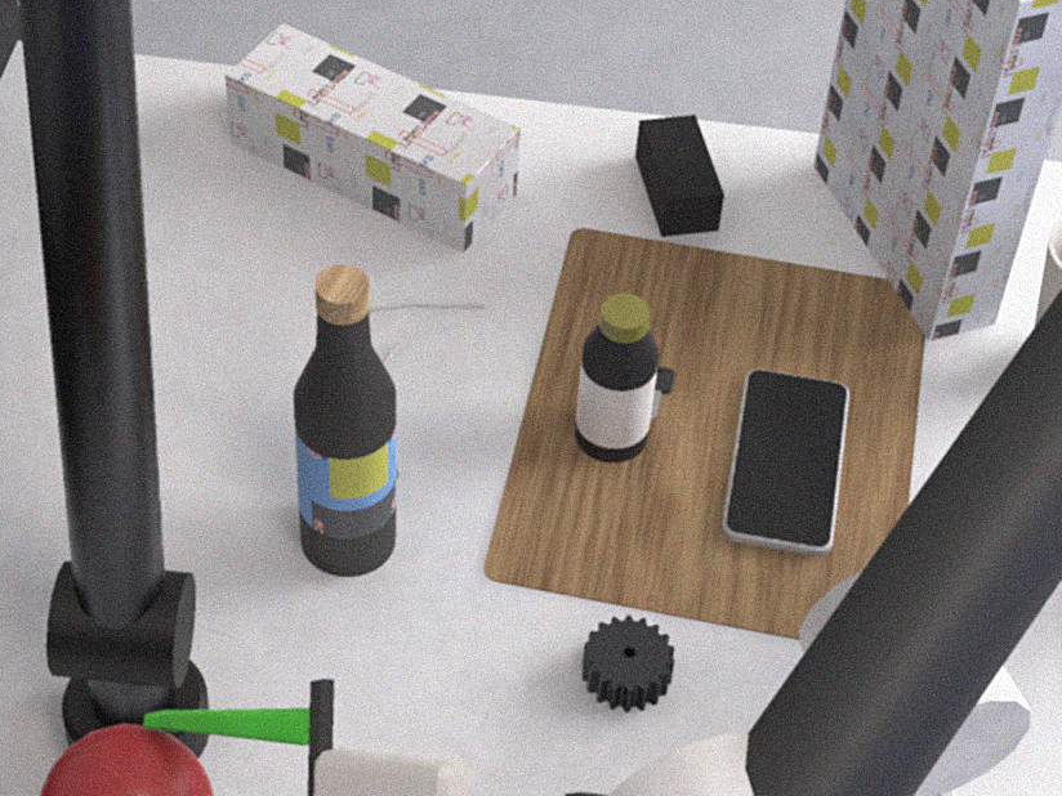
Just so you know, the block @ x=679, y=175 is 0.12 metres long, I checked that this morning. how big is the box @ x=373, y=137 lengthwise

0.29 metres

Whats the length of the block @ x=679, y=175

0.12 metres

